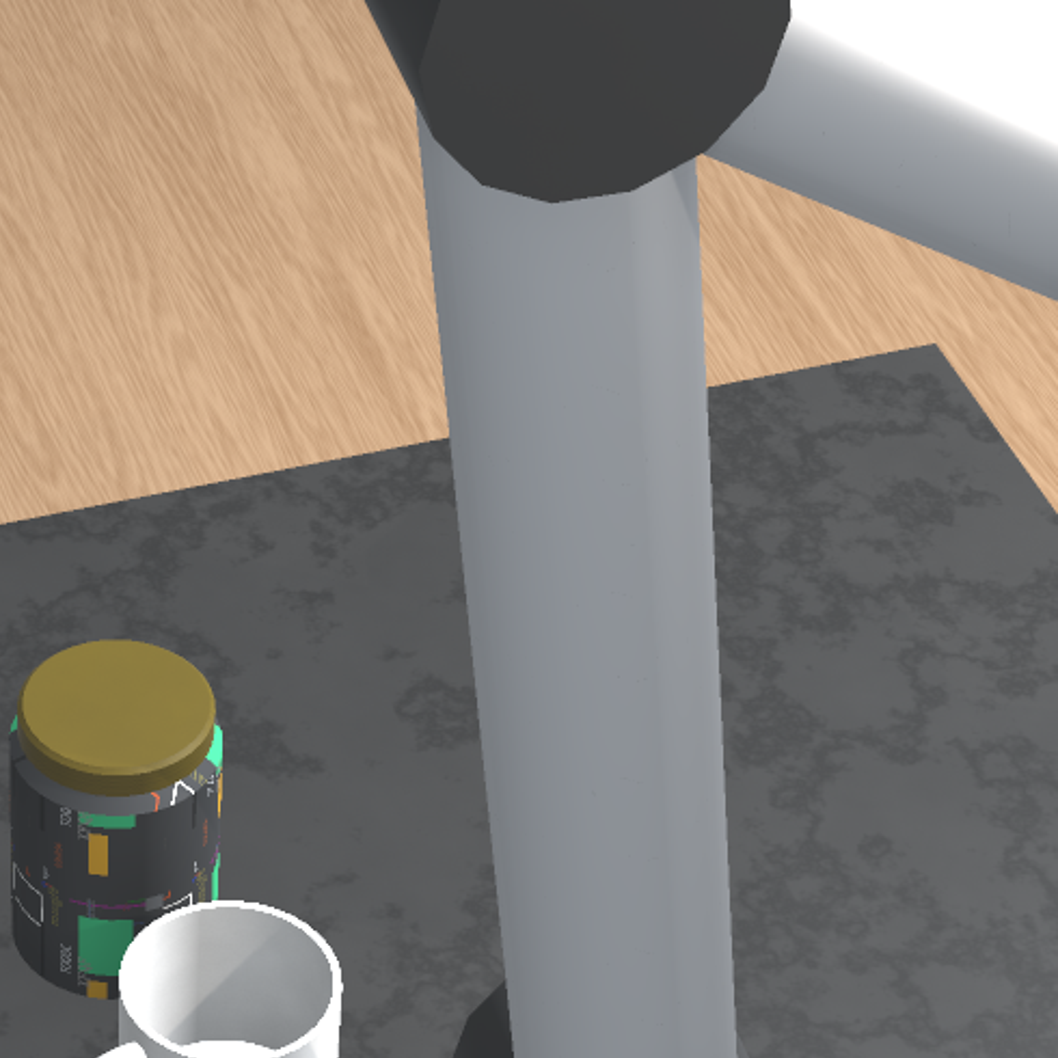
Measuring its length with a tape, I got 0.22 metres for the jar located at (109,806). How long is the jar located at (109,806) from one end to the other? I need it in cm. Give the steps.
Actual size = 22.0 cm (from the question)
So the length is 22.0 cm.
